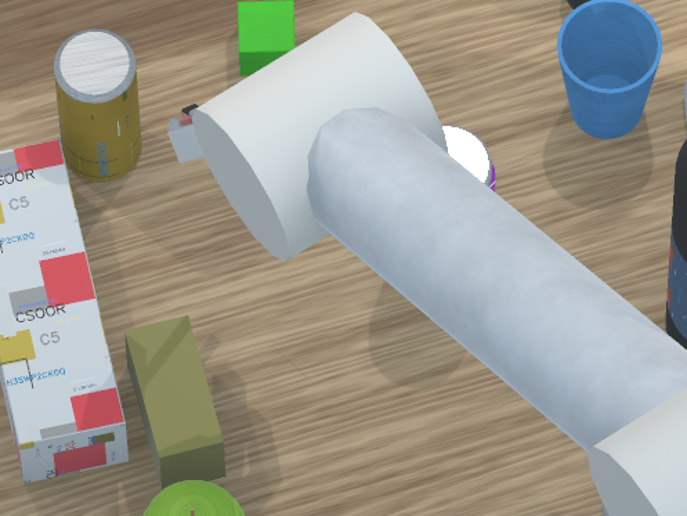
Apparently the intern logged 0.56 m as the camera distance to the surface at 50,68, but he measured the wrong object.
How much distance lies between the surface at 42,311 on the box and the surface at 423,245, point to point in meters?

0.55 m or so.

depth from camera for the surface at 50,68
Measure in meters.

Roughly 6.21 m from the viewpoint.

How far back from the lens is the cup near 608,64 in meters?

It's about 5.47 m away.

